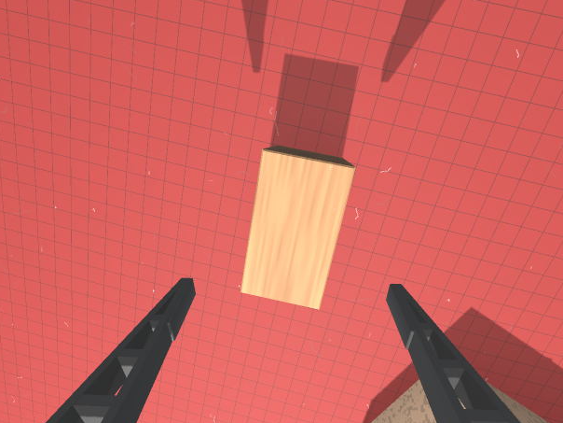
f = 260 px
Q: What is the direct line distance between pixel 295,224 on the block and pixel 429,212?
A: 128 millimeters
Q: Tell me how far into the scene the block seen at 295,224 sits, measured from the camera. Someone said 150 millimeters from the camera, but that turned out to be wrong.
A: 156 millimeters
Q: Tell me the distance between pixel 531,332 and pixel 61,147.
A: 454 millimeters
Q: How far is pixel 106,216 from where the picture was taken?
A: 251 millimeters
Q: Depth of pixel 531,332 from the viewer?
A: 232 millimeters
